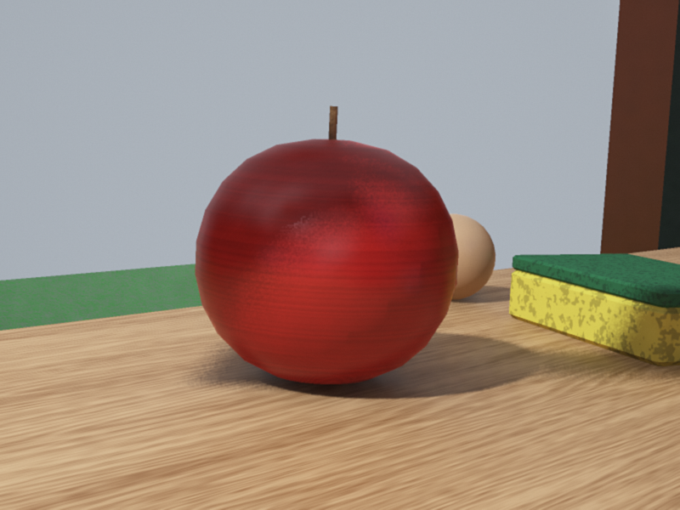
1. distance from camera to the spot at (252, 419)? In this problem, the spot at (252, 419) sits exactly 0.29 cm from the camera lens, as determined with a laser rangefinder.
Roughly 0.293 meters. The 0.29 cm figure must have the wrong number or unit.
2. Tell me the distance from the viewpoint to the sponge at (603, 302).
Around 0.408 meters.
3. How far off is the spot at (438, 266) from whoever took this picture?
Around 0.315 meters.
